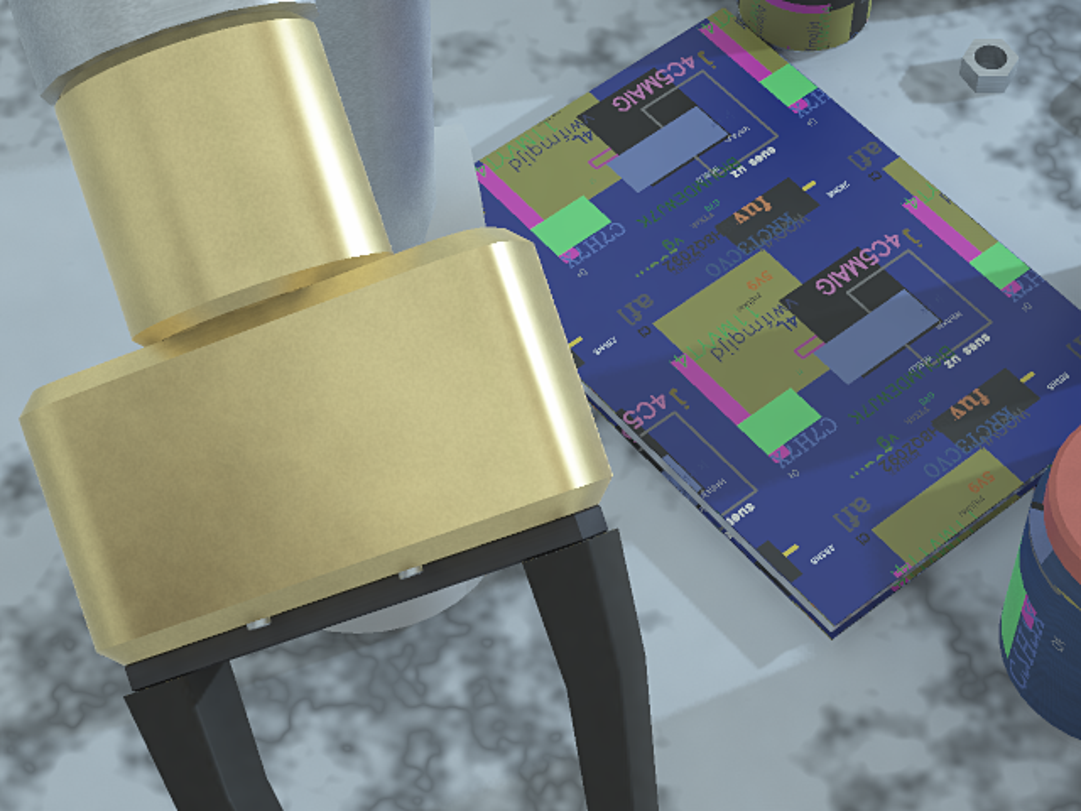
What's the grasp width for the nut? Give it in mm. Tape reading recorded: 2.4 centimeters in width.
24 millimetres

